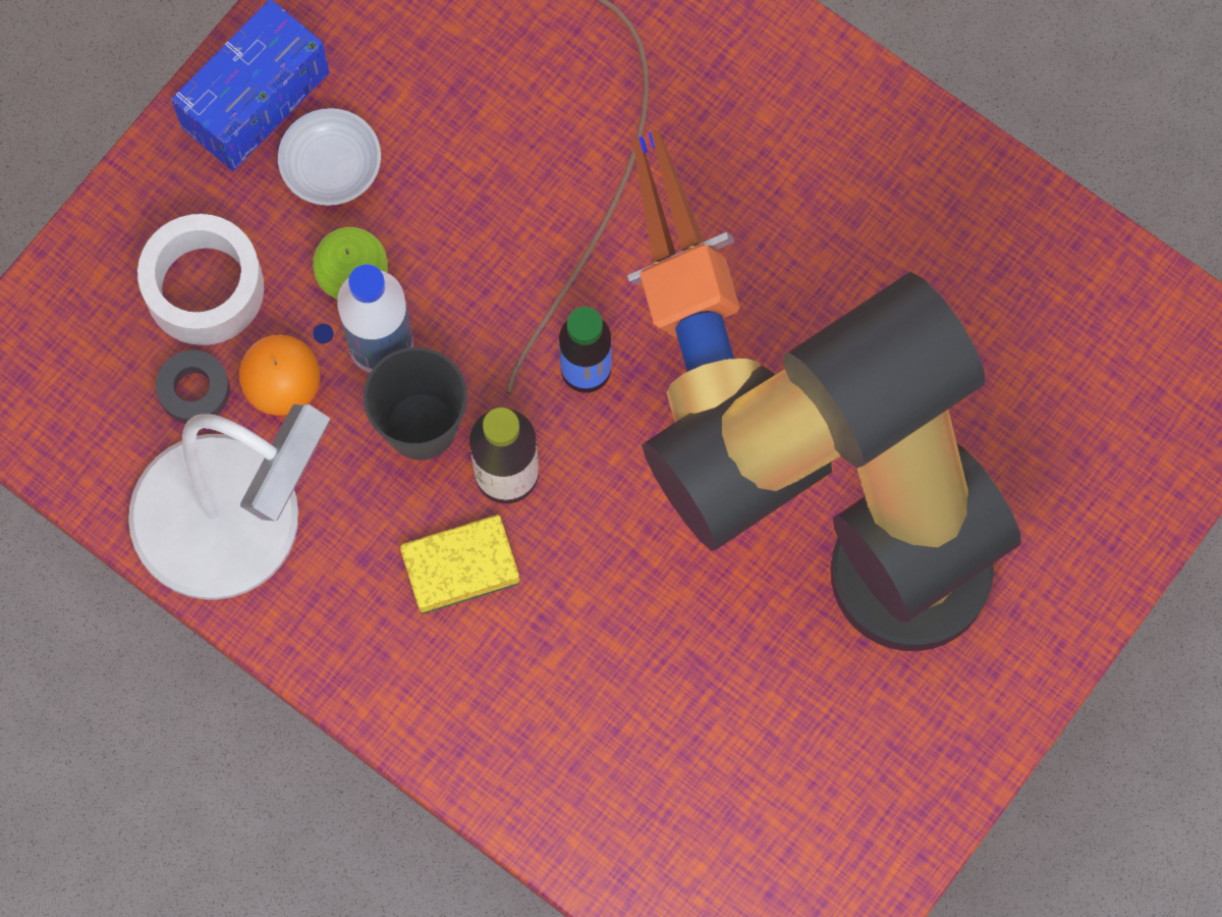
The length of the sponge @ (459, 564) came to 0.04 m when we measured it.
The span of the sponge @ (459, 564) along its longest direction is 0.04 m.
